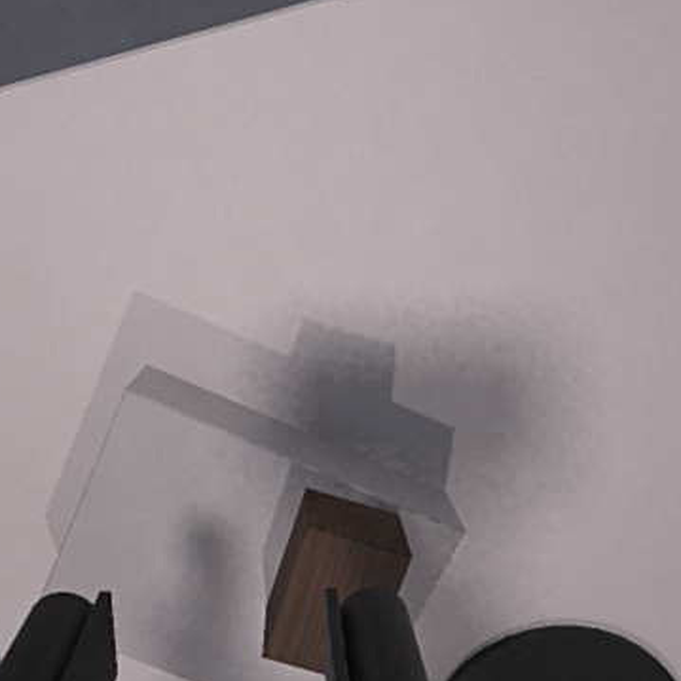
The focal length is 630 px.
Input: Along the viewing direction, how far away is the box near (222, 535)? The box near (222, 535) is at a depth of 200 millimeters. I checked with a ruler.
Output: 200 millimeters.
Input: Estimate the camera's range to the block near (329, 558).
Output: 177 millimeters.
